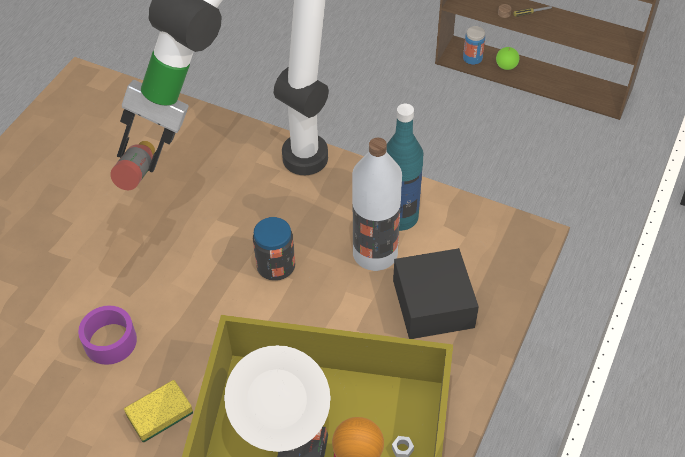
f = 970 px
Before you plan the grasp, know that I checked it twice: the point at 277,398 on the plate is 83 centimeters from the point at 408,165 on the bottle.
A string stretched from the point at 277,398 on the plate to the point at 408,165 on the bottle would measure 83 centimeters.
